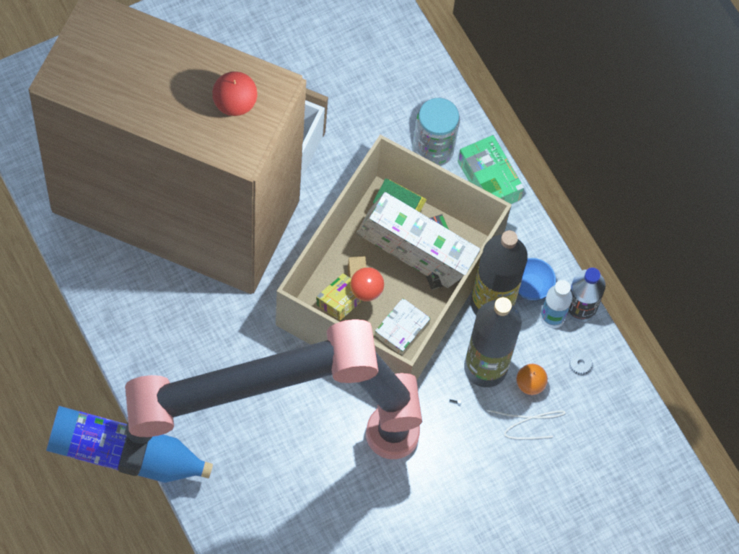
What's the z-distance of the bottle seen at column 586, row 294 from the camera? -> 418 centimeters.
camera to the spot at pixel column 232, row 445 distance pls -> 414 centimeters.
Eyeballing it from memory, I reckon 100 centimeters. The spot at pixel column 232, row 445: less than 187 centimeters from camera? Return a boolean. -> False
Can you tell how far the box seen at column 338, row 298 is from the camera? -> 419 centimeters.
